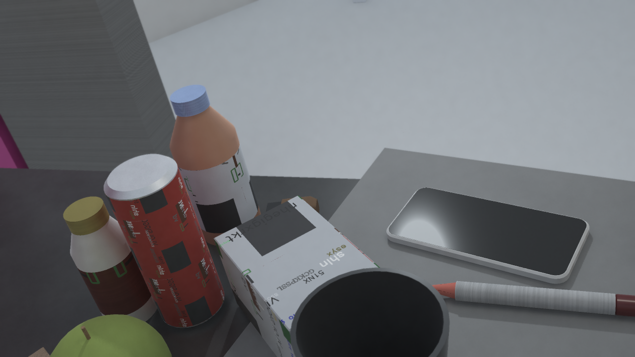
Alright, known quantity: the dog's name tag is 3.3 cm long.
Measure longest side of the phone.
14.8 cm
